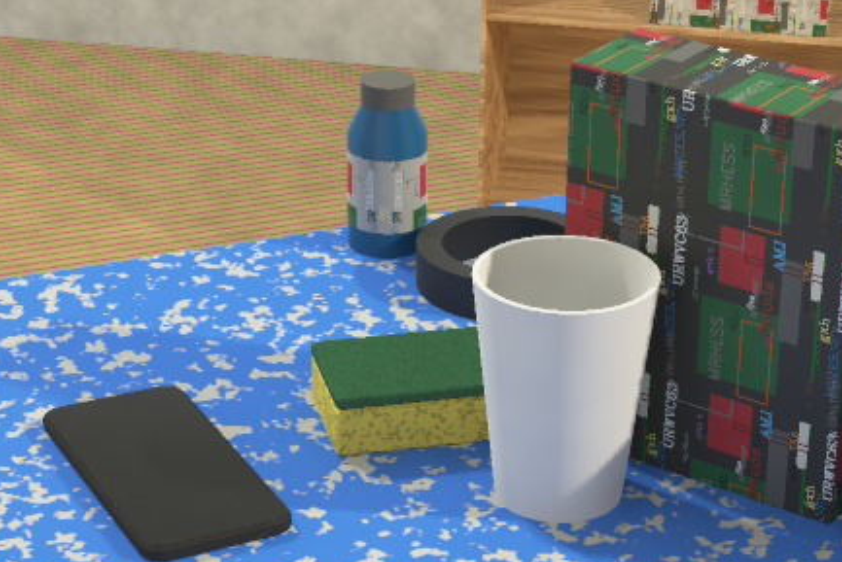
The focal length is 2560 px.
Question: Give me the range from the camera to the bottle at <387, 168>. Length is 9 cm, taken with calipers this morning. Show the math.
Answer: Physical size = 9.0 cm (from the question)
Edge pixels: (386, 70), (386, 257)
Size in the image = 257 - 70 = 187 px
Distance = focal length * physical size / size in the image = 2560 * 9.0 / 187 = 123.2 cm
